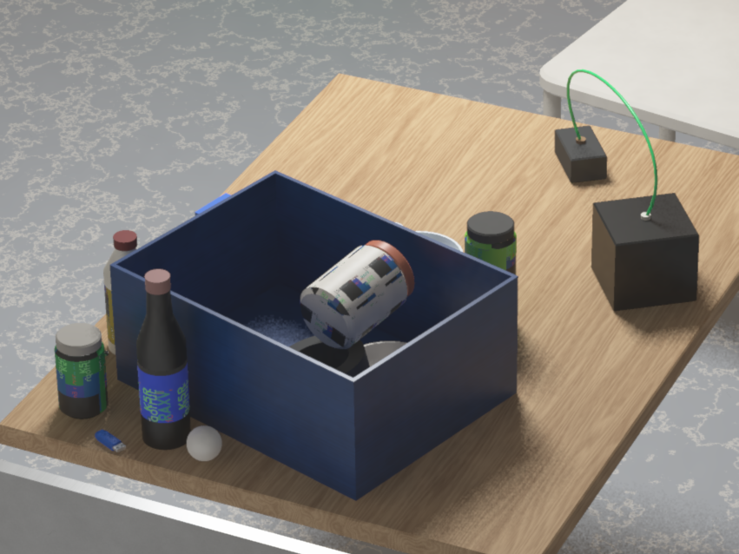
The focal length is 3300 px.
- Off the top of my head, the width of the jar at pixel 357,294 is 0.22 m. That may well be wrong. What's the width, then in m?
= 0.09
